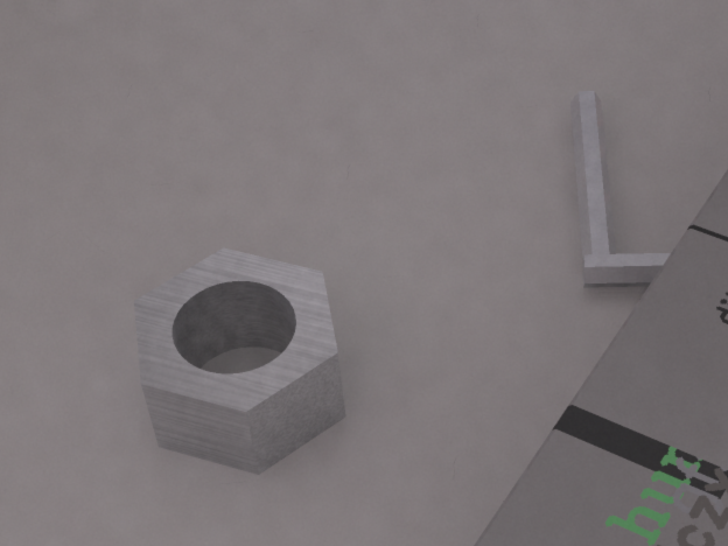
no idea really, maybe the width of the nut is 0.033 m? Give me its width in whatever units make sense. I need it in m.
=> roughly 0.038 m
